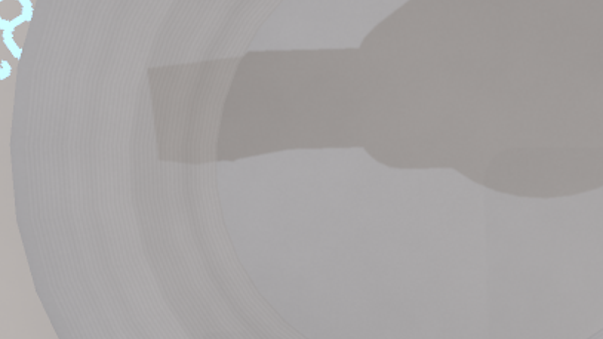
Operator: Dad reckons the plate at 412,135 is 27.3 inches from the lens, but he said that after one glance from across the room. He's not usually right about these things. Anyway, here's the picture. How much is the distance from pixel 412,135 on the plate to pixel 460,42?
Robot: ~1 inch.
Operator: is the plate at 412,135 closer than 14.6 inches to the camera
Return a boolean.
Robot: True
